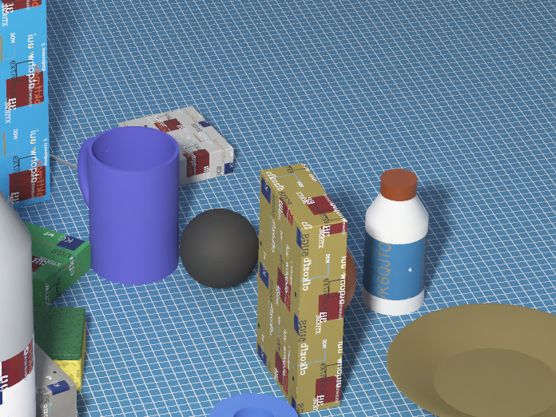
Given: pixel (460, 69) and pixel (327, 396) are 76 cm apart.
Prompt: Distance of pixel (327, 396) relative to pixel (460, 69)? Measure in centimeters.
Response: 76cm

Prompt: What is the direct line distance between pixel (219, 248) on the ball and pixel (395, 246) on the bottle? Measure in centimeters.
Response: 19cm

